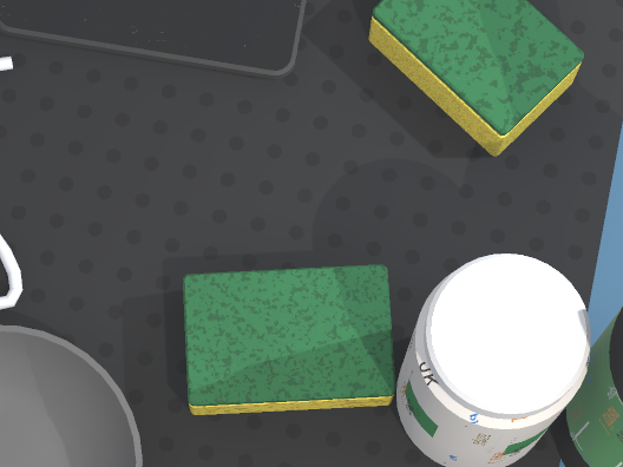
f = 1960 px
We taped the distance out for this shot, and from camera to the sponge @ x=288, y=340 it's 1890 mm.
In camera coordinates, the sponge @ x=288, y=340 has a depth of 1890 mm.
